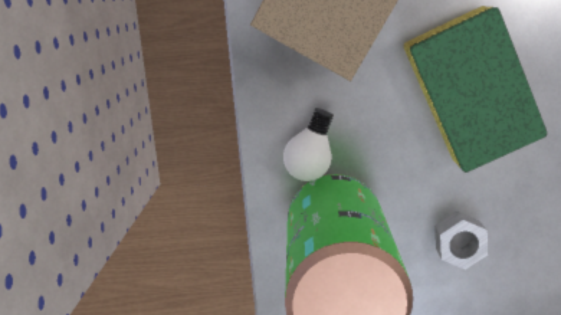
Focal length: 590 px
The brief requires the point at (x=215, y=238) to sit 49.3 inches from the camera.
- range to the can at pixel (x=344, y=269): 11.7 inches
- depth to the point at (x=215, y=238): 43.5 inches
